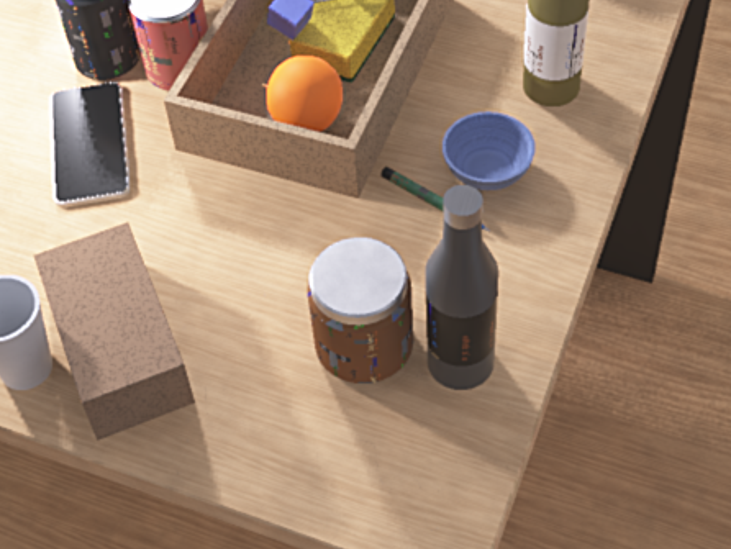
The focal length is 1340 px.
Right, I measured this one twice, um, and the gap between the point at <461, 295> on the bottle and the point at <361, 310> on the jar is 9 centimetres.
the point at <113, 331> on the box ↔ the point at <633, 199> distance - 109.3 centimetres
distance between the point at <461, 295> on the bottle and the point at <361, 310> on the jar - 9 centimetres
